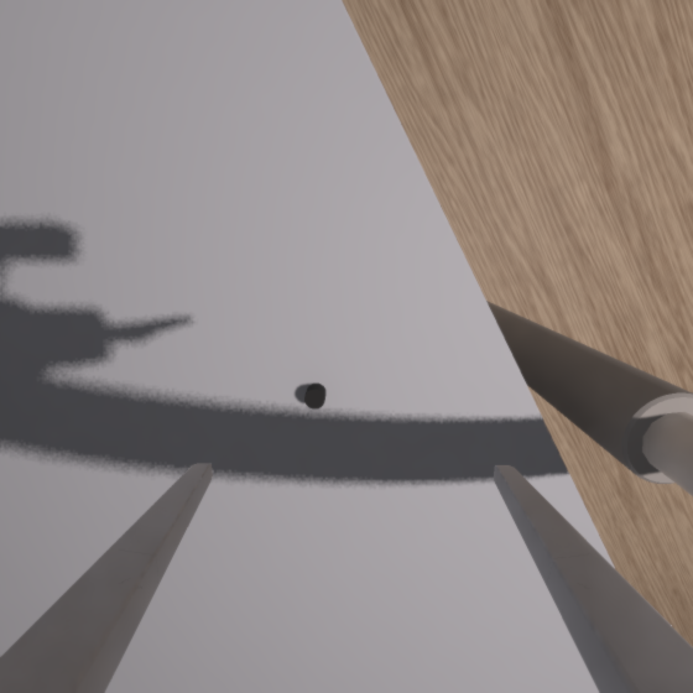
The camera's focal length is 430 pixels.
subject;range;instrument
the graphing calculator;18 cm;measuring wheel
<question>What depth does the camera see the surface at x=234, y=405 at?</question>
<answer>Approx. 40.5 cm.</answer>
